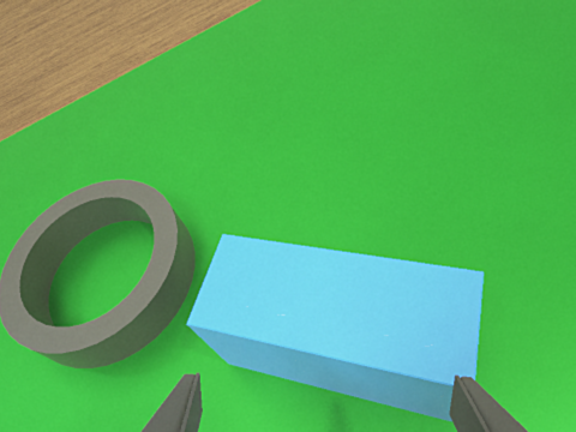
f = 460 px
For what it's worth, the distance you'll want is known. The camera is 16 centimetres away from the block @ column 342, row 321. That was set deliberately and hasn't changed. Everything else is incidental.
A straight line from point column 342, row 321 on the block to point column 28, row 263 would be 18.1 centimetres long.
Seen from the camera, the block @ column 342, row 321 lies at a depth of 16 centimetres.
